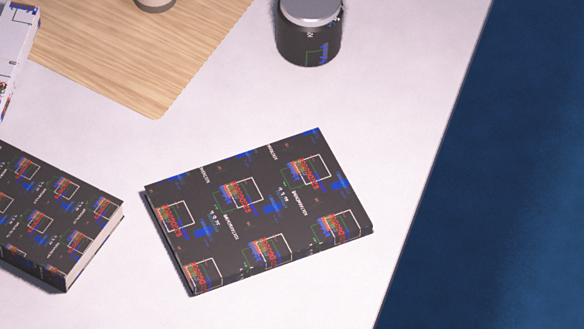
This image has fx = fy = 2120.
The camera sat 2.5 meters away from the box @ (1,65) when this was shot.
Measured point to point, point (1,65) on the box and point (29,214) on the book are 0.2 meters apart.
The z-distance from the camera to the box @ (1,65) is 2.5 meters.
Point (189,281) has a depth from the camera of 2.4 meters.
